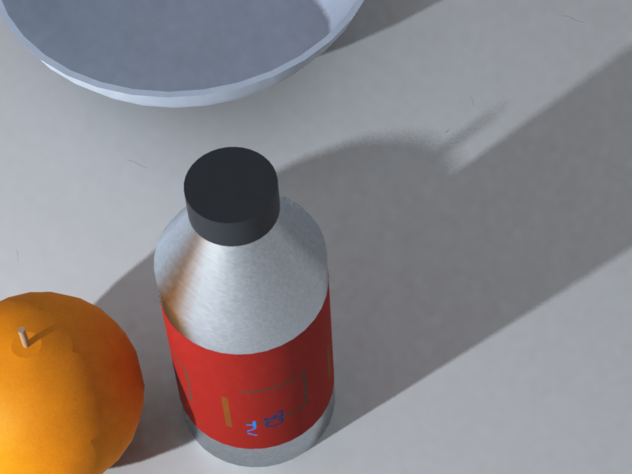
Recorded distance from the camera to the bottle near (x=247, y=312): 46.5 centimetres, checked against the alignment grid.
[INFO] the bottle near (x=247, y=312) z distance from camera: 46.5 centimetres.
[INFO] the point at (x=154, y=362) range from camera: 55.5 centimetres.
